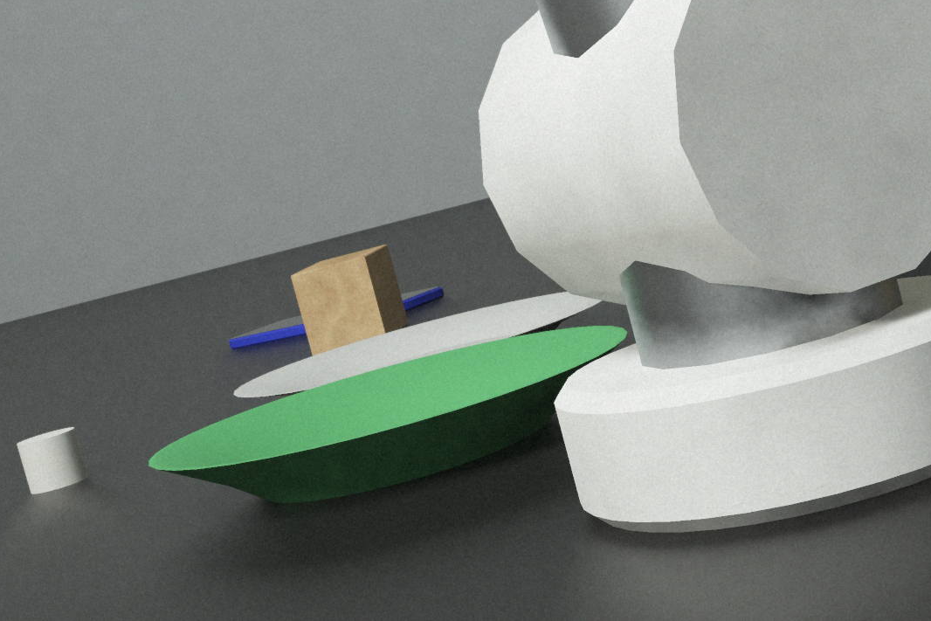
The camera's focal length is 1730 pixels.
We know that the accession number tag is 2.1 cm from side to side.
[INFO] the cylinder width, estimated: 2.5 cm
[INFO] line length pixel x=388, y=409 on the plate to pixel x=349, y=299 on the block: 37 cm
